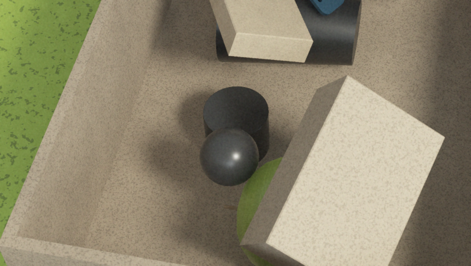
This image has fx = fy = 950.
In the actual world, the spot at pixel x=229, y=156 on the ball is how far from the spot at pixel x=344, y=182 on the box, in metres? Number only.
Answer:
0.091
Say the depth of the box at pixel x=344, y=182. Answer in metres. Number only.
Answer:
0.558
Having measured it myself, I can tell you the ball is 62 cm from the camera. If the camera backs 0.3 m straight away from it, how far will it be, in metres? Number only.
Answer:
0.92
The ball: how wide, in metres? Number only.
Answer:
0.039
